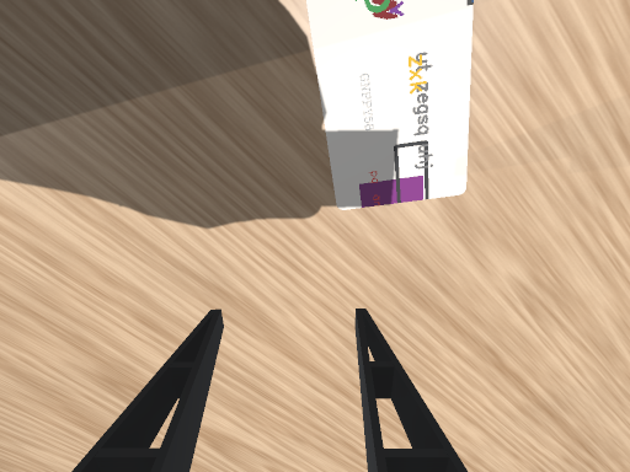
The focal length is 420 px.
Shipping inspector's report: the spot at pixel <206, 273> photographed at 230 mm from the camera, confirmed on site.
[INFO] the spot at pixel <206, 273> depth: 230 mm
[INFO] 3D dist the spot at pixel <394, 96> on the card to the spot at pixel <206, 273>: 133 mm
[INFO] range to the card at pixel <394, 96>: 177 mm
